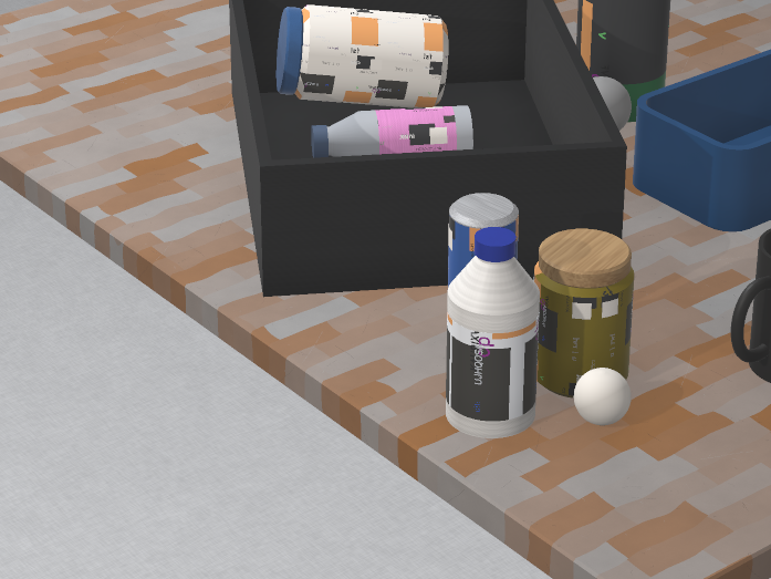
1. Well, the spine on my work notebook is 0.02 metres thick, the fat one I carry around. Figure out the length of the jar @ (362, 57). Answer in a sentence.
The longest visible dimension of the jar @ (362, 57) is 0.15 metres.
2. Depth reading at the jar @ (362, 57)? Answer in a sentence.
The range from the camera to the jar @ (362, 57) is 2.01 metres.
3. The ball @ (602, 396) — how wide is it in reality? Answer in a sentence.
The width of the ball @ (602, 396) is 0.04 metres.
